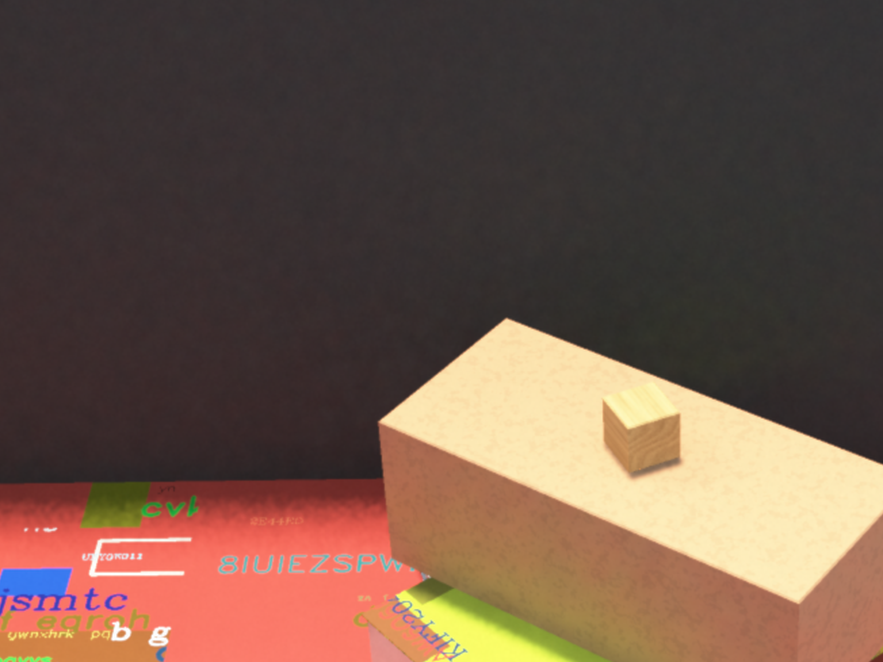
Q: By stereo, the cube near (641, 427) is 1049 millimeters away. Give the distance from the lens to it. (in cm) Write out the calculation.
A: Depth = 104.9 cm (given)
Answer: 104.9 cm
